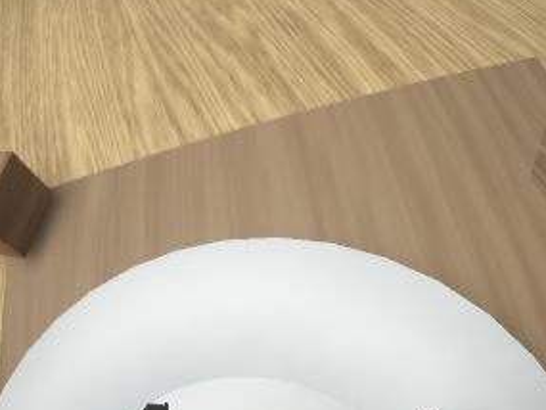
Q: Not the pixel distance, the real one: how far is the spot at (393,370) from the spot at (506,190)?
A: 84 mm
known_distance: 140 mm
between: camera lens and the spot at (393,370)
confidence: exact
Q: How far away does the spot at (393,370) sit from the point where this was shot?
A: 140 mm
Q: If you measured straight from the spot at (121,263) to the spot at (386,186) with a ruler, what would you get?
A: 115 mm
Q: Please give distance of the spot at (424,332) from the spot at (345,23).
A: 175 mm
